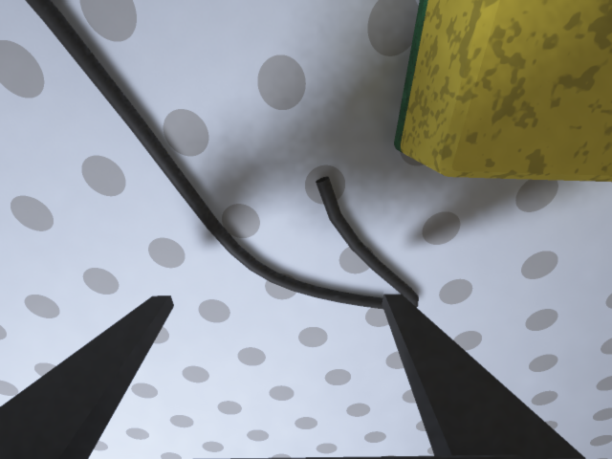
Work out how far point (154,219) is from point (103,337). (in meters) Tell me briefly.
Somewhere around 0.047 meters.
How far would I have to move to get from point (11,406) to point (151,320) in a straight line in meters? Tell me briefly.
It's about 0.033 meters.
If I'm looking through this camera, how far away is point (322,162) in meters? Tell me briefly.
Approximately 0.097 meters.
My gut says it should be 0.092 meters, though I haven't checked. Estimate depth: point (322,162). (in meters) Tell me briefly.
About 0.097 meters.
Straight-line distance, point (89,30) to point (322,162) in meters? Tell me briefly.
It's about 0.083 meters.
